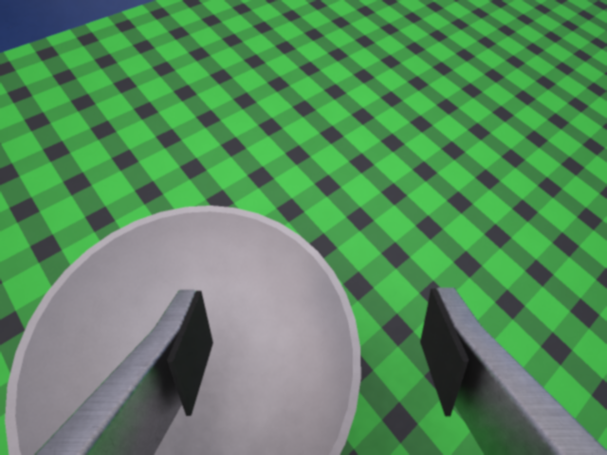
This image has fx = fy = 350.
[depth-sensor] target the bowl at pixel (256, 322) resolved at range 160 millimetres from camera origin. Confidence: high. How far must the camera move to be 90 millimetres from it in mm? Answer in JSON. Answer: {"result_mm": 70}
